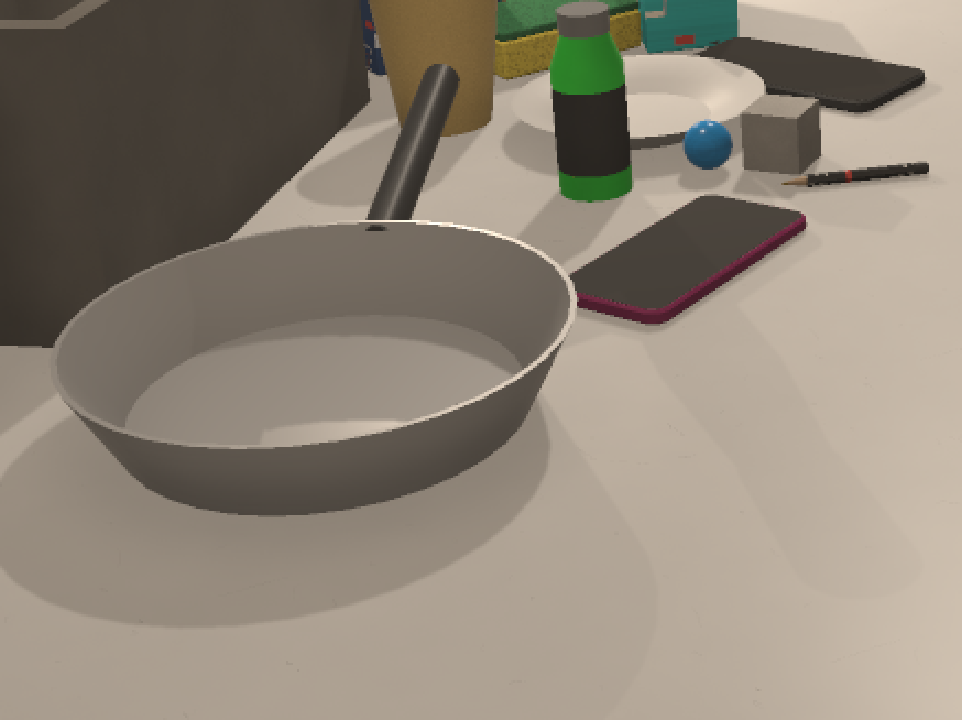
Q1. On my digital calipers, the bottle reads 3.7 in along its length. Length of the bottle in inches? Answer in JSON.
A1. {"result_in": 3.7}

